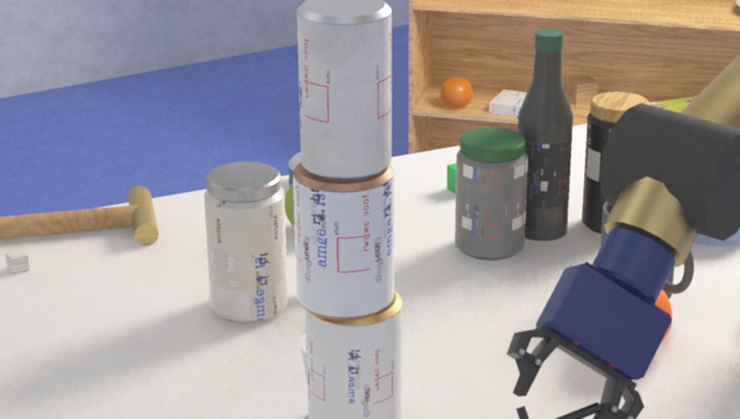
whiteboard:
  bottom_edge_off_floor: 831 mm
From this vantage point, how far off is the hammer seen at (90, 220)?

~1673 mm

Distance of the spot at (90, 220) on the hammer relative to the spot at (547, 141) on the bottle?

~515 mm

